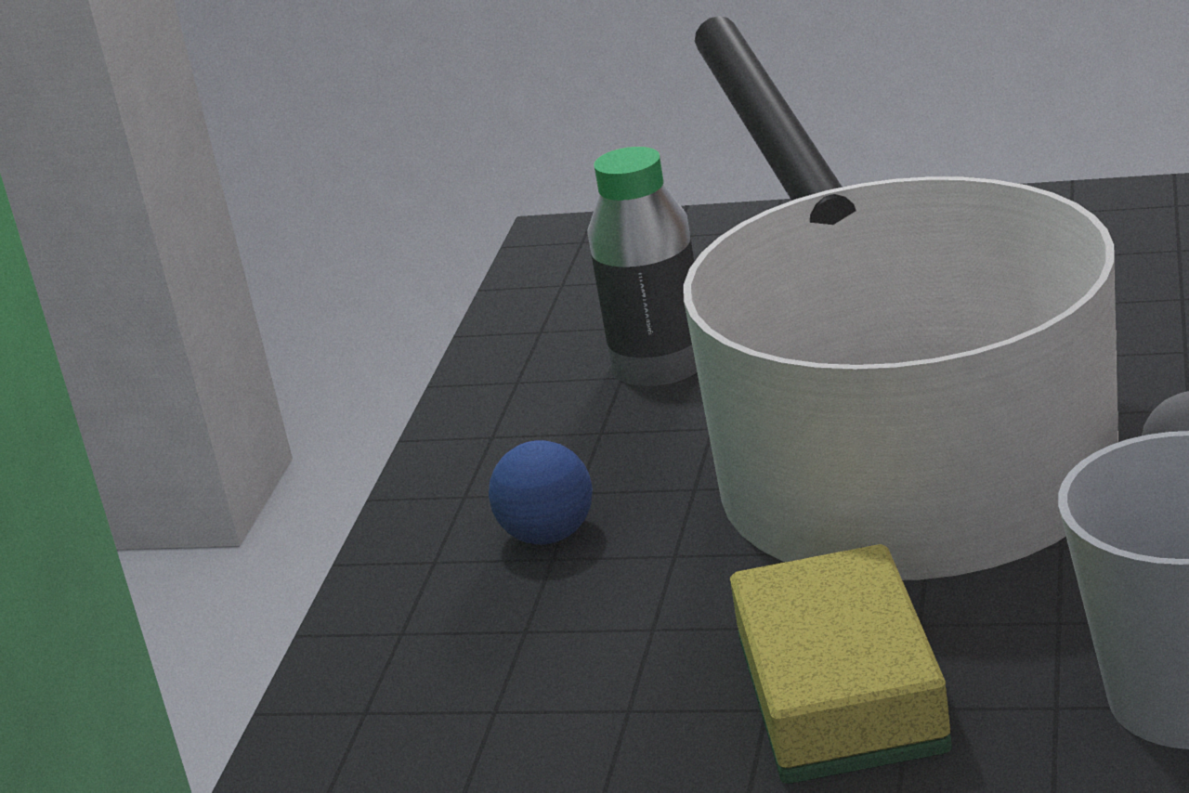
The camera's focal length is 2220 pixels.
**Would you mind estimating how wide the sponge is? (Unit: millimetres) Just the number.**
62

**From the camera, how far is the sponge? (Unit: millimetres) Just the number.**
765

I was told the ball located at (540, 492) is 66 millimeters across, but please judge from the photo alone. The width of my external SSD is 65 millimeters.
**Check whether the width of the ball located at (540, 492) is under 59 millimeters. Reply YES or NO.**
YES

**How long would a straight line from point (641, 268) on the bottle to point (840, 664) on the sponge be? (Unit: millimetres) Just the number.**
286

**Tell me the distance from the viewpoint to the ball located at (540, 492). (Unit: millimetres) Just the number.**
896

